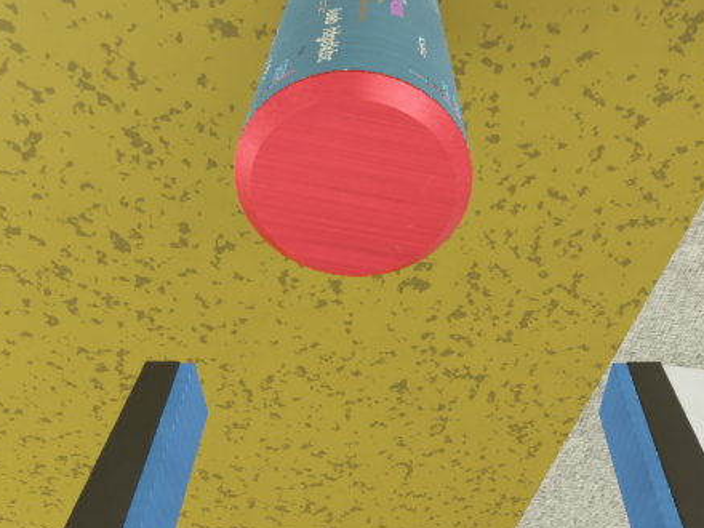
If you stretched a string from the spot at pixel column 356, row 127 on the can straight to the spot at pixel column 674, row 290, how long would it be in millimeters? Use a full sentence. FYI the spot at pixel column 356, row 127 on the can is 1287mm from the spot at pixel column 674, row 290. Taking depth into account, the spot at pixel column 356, row 127 on the can and the spot at pixel column 674, row 290 are 1287mm apart.
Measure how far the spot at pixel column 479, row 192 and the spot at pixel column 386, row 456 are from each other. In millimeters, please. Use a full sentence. Going straight from the spot at pixel column 479, row 192 to the spot at pixel column 386, row 456 covers 178mm.
